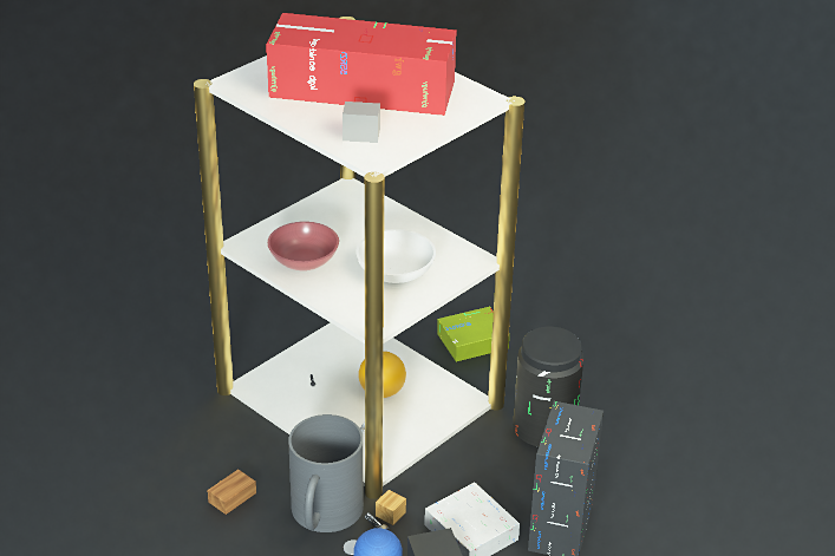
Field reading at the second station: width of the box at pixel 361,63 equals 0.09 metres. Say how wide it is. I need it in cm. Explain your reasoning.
True span: about 9.0 cm (from the question)
No estimate is needed, so the answer is 9.0 cm.
